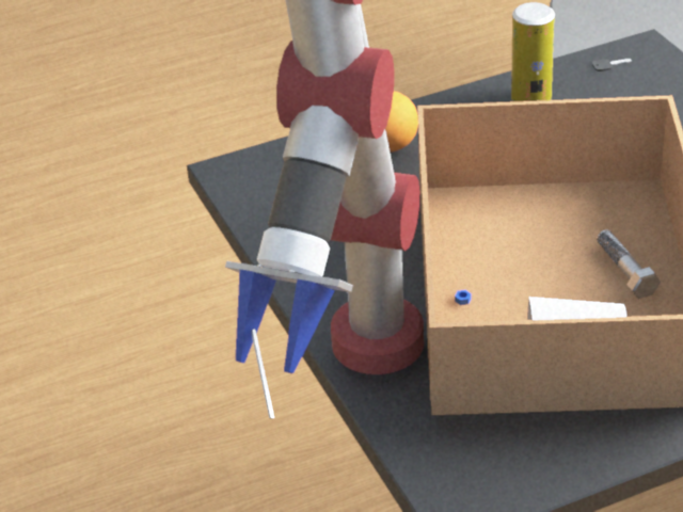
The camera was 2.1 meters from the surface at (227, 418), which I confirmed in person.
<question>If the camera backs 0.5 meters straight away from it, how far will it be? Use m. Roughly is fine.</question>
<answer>2.6</answer>
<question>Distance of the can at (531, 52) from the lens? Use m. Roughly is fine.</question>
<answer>1.4</answer>
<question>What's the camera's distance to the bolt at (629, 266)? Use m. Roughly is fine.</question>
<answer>1.2</answer>
